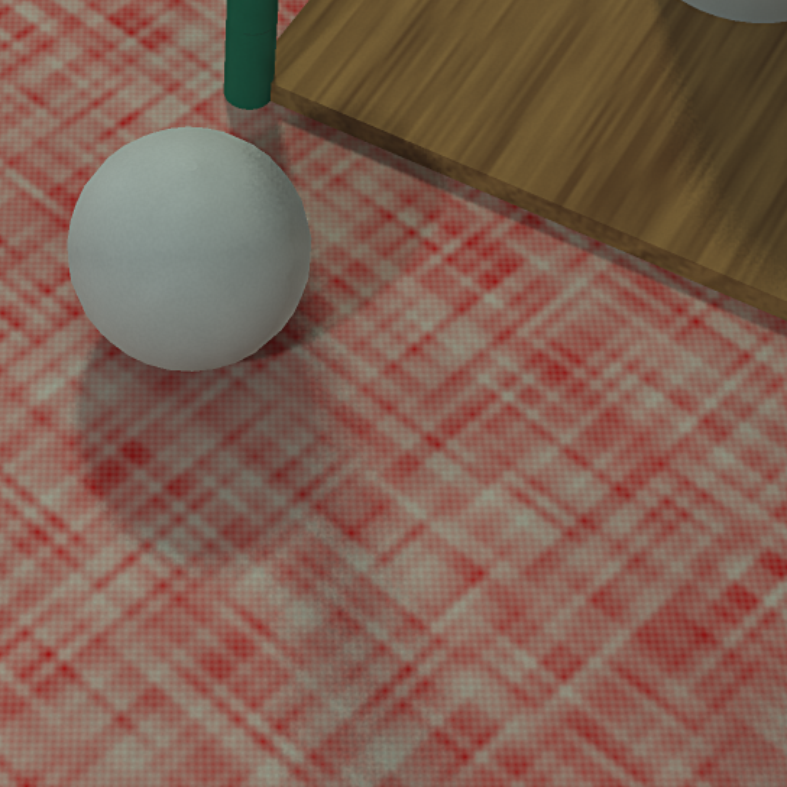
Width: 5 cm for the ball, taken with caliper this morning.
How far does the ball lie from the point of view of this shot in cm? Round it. 48
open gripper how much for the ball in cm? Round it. 5
